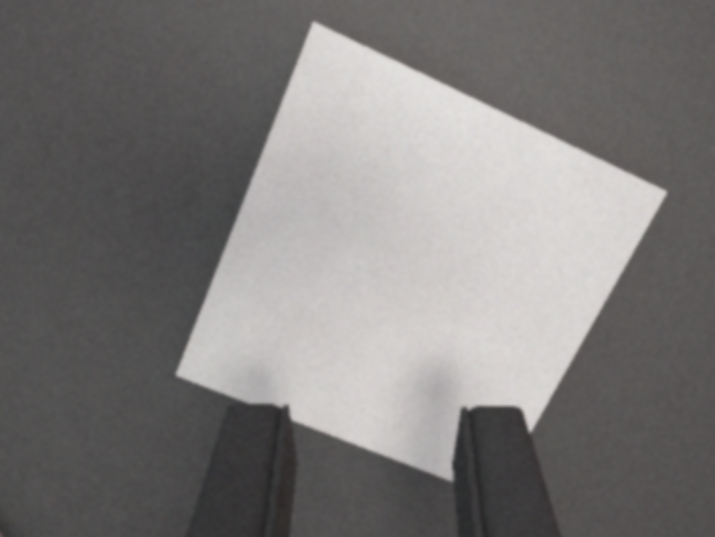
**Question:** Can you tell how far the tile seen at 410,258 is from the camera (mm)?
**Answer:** 147 mm

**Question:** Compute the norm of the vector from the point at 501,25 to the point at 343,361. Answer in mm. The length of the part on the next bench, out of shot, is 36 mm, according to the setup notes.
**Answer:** 83 mm

